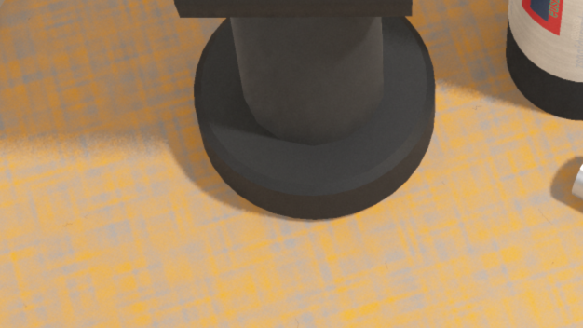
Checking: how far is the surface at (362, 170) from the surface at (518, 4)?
10.6 cm
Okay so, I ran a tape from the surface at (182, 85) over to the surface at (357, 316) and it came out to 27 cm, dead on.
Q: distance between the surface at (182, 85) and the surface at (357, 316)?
27 cm
